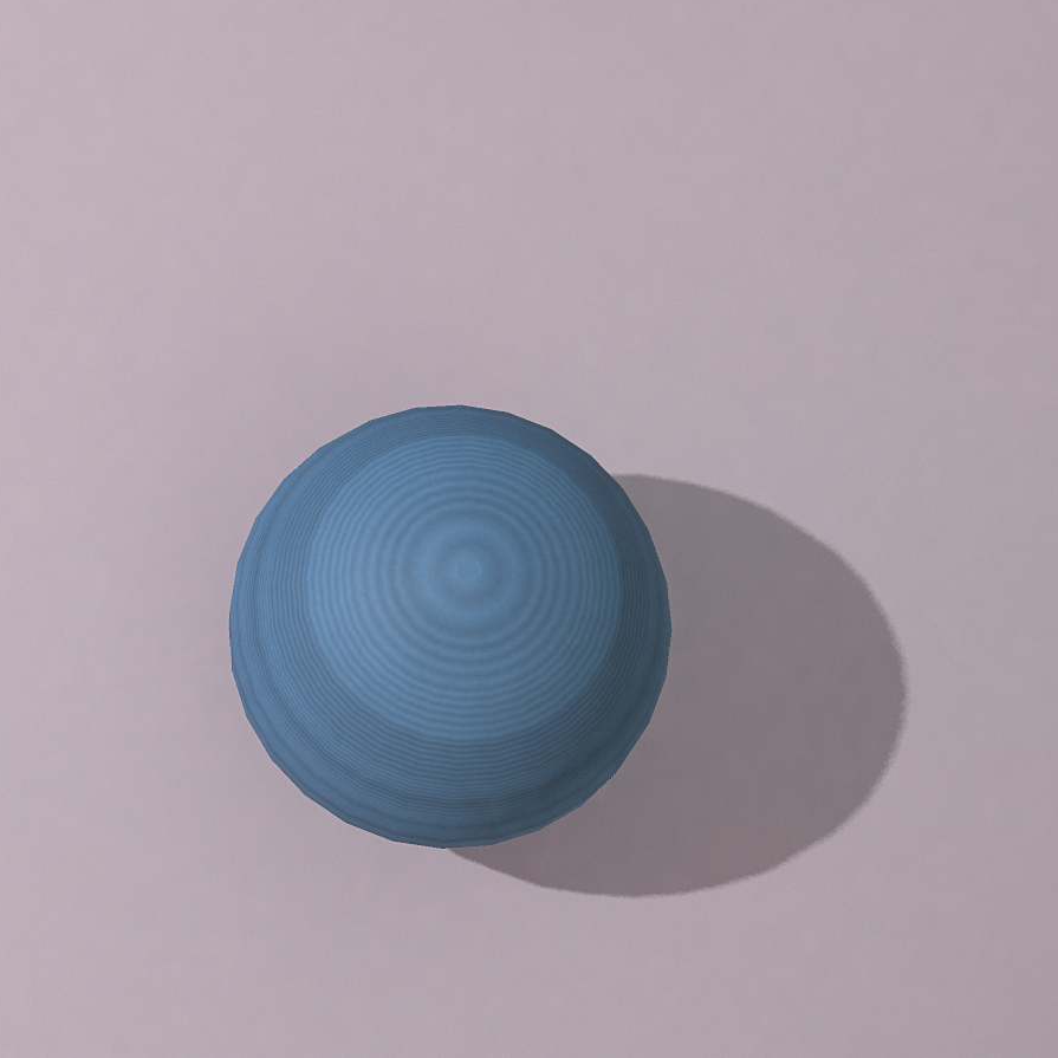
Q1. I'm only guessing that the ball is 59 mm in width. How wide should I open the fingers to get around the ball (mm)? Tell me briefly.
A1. Maybe 55 mm.

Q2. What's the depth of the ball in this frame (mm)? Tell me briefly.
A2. The depth is 435 mm.

